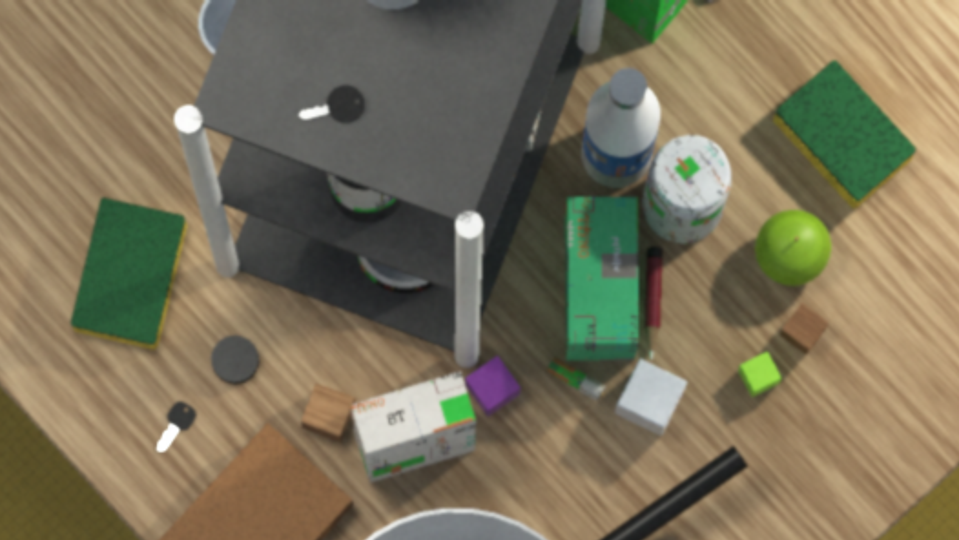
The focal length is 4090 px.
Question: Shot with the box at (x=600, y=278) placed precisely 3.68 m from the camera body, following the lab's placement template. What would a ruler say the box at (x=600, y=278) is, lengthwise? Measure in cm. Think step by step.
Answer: Depth ≈ 368.0 cm, as given
Edges: (601, 197), (601, 358)
Size in the image = 358 - 197 = 161 px
Real size = depth * size in the image / focal length = 368.0 * 161 / 4090 = 14.5 cm
